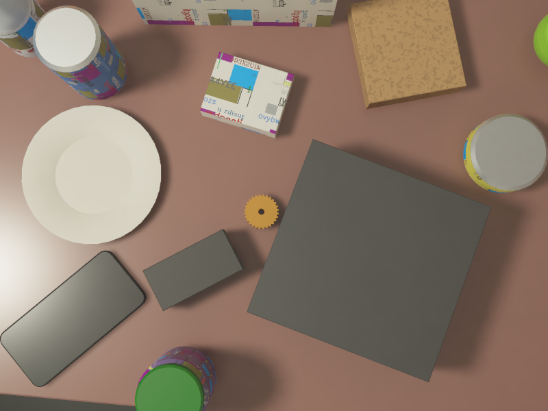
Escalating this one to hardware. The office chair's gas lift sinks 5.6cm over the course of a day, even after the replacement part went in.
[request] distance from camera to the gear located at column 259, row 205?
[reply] 72.1cm.
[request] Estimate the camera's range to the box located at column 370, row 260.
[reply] 64.7cm.
